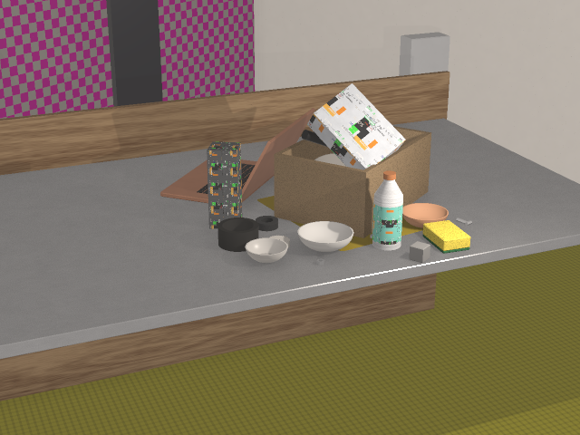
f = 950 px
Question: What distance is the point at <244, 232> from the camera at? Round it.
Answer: 2.2 m.

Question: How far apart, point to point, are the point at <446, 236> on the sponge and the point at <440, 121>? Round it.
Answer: 1.1 m.

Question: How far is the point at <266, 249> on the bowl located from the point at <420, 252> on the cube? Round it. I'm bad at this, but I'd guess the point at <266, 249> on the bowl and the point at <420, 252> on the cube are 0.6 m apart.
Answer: 0.4 m.

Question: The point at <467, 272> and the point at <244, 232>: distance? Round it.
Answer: 1.8 m.

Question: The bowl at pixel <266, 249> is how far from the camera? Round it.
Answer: 2.2 m.

